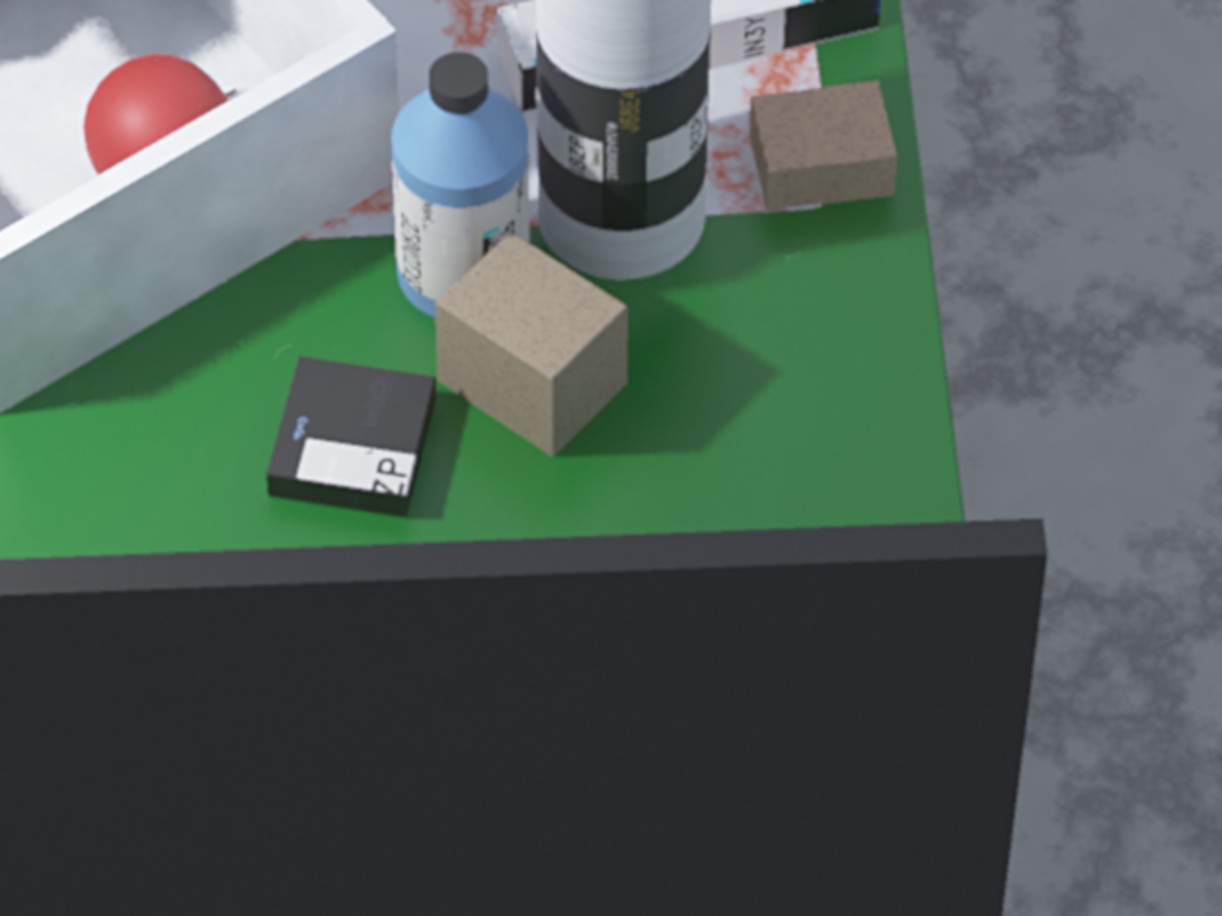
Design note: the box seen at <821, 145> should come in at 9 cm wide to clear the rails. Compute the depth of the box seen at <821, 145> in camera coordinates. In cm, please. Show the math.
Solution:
Physical size ≈ 7.3 cm
Edges: (753, 153), (890, 137)
Apparent size = √((890 − 753)² + (153 − 137)²) = 138 px
Focal length ≈ 5100 px
Depth = focal length × physical size / apparent size = 5100 × 7.3 / 138 = 269.8 cm
